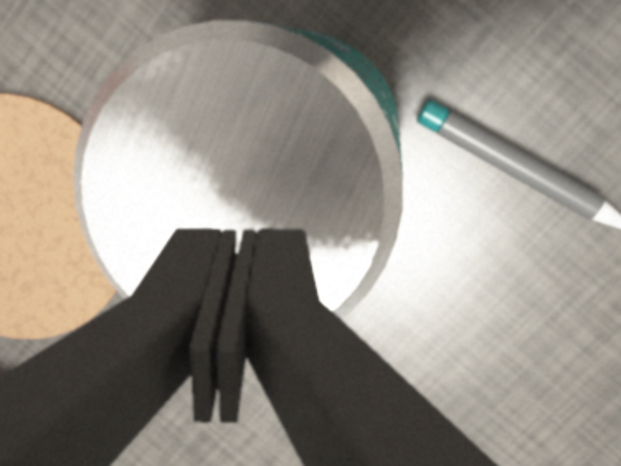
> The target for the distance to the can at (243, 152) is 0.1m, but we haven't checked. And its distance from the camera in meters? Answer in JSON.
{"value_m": 0.139}
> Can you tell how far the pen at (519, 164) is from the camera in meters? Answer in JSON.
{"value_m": 0.231}
